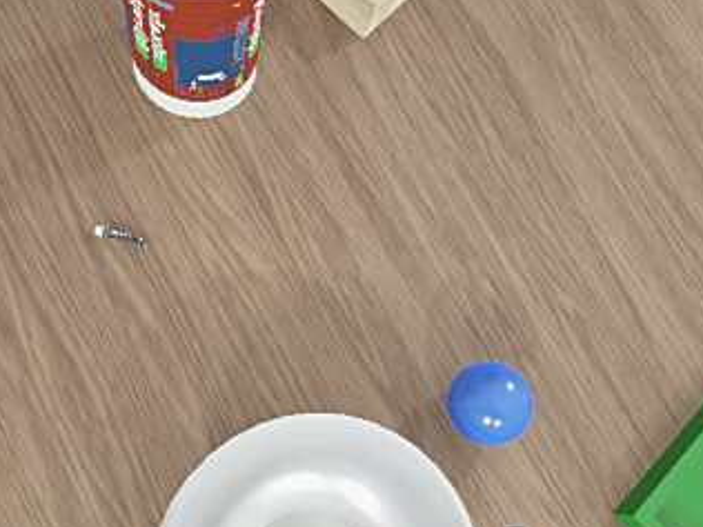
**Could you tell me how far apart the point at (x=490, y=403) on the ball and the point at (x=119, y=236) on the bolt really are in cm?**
18.8 cm

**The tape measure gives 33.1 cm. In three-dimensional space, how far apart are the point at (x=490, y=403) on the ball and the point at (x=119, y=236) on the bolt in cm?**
33.1 cm

